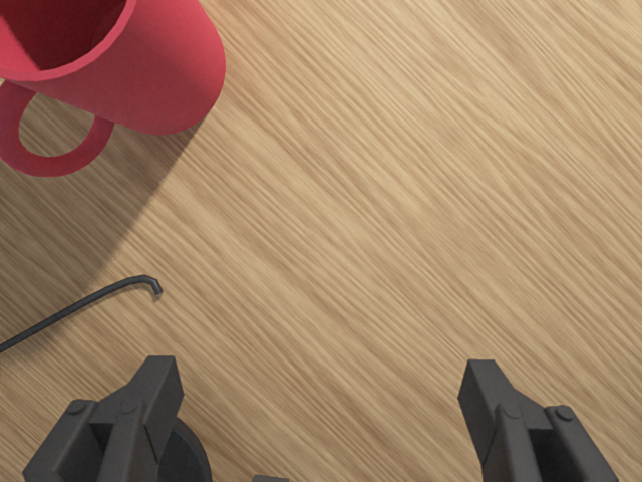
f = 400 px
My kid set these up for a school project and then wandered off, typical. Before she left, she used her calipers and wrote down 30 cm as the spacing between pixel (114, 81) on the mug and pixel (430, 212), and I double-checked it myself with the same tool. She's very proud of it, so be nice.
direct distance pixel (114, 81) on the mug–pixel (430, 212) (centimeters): 30
